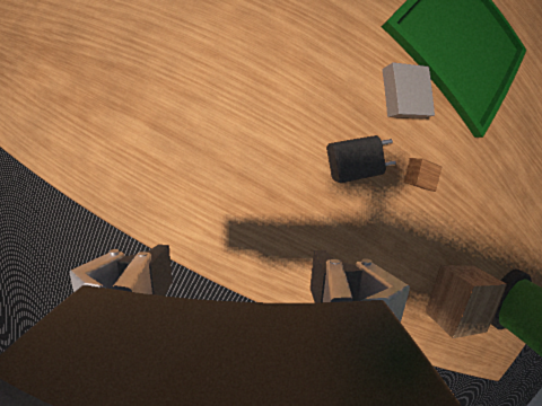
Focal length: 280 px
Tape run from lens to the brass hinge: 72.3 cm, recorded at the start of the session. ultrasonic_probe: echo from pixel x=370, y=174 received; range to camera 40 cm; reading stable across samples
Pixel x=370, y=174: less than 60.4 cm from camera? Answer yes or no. yes
